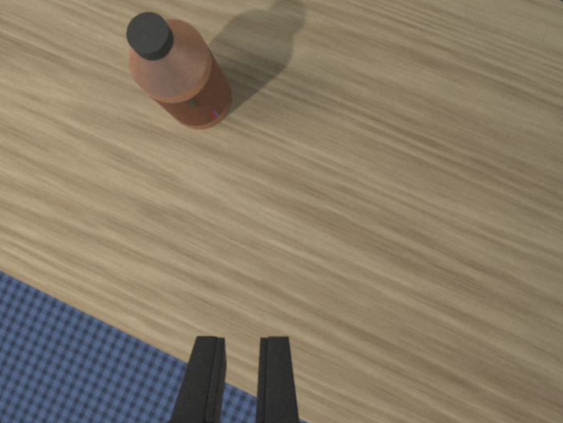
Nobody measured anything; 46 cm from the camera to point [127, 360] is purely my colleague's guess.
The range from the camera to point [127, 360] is 110.2 cm.
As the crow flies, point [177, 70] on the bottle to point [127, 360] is 88.1 cm.
